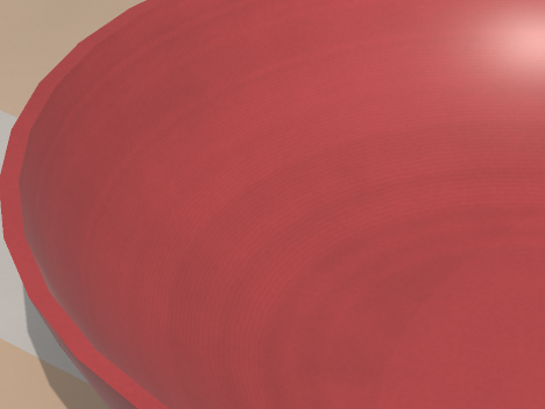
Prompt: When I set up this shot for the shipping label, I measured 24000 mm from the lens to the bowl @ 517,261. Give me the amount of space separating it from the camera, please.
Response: It looks closer to 325 mm, so I'd double-check that 24000 mm.

